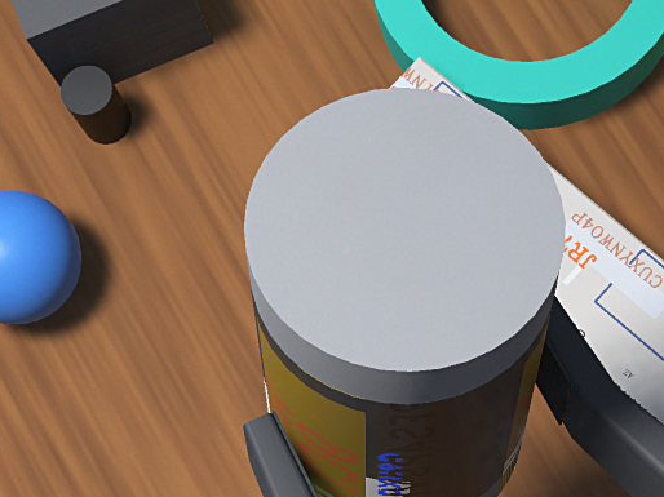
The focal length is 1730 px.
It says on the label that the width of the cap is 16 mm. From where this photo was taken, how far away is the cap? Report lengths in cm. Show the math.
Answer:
Real size ≈ 1.6 cm, as given
Opposite edges: (75, 118), (116, 91)
Apparent size = sqrt((116 - 75)^2 + (118 - 91)^2) = 49 px
Depth = focal length * real size / apparent size = 1730 * 1.6 / 49 = 56.5 cm
